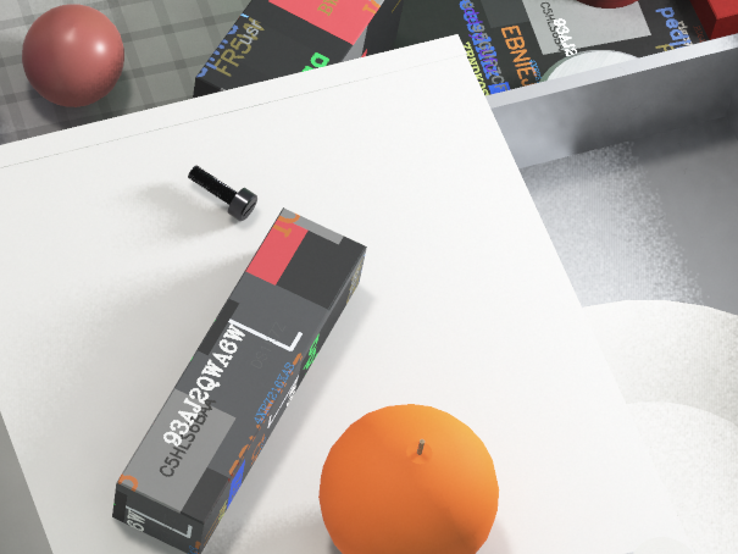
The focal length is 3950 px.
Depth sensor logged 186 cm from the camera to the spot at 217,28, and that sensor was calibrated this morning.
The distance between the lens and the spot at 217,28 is 186 cm.
